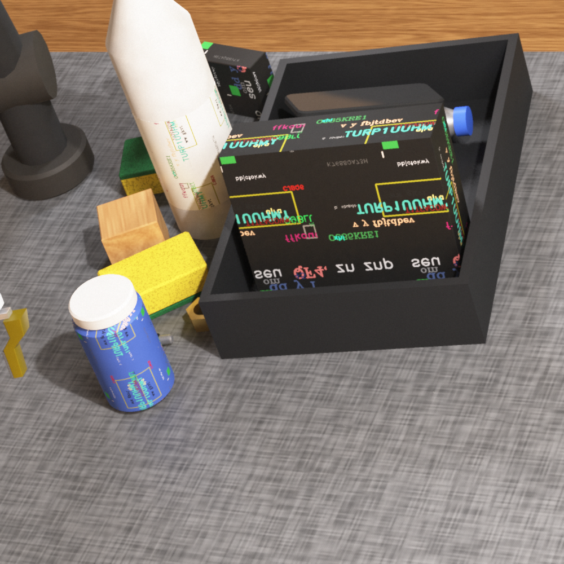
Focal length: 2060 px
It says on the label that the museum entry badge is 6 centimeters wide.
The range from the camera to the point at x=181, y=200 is 209 centimeters.
